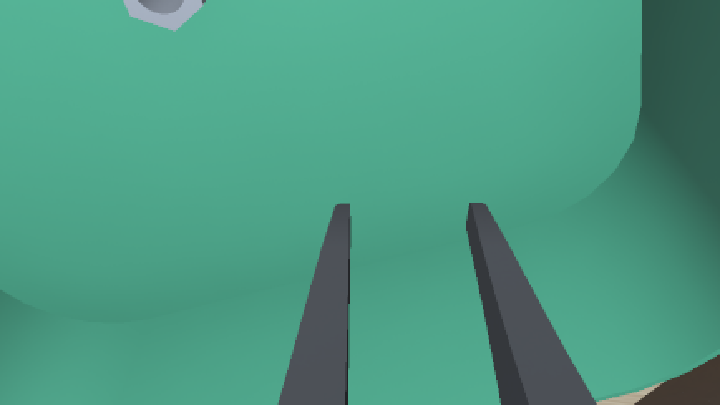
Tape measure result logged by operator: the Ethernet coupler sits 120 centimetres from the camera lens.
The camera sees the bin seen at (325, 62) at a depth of 15.1 centimetres.
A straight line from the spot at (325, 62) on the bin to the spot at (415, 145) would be 4.3 centimetres long.
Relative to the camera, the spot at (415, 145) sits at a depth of 17.4 centimetres.
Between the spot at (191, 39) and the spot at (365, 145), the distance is 6.4 centimetres.
